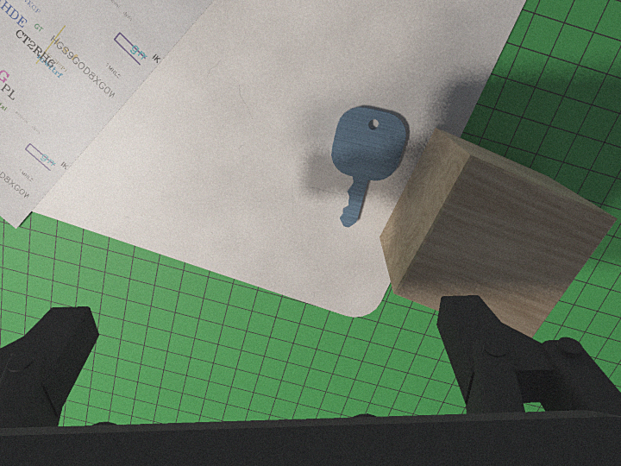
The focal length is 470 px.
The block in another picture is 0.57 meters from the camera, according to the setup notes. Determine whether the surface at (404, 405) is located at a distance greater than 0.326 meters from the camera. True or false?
false

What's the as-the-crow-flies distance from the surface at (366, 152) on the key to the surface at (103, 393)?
That's roughly 0.18 meters.

